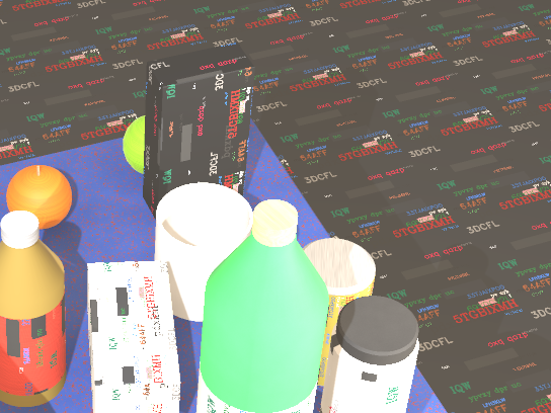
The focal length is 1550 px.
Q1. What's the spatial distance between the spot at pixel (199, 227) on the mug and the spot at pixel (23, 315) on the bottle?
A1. 24.8 cm.

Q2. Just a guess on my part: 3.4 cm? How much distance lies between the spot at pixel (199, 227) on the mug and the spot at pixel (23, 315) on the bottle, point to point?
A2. 24.8 cm.

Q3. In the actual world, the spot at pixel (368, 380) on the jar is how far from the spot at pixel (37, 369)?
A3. 27.8 cm.

